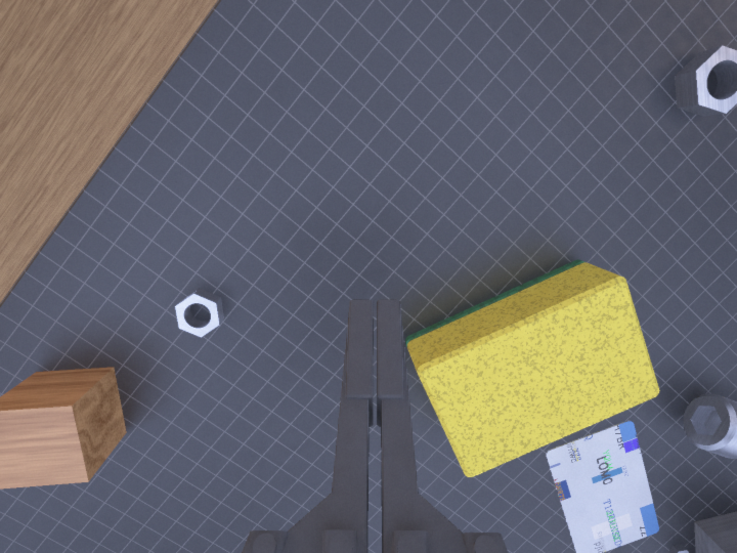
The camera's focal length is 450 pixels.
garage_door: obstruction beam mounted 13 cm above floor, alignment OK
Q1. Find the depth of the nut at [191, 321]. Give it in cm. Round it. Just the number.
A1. 22

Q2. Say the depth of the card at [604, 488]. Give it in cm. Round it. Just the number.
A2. 27

